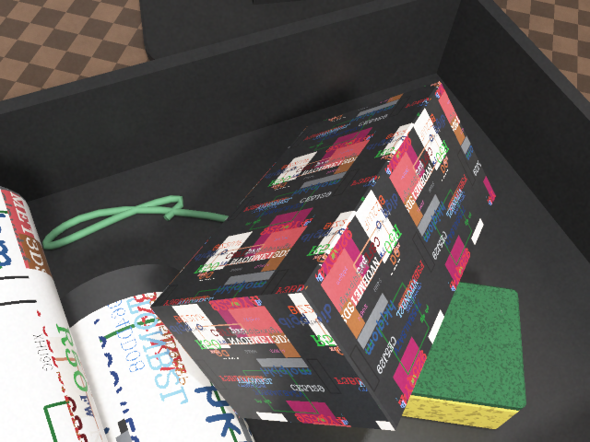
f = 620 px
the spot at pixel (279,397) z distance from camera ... 224 millimetres
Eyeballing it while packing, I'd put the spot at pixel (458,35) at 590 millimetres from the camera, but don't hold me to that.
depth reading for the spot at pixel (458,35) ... 407 millimetres
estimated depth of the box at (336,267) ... 191 millimetres
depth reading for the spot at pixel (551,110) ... 352 millimetres
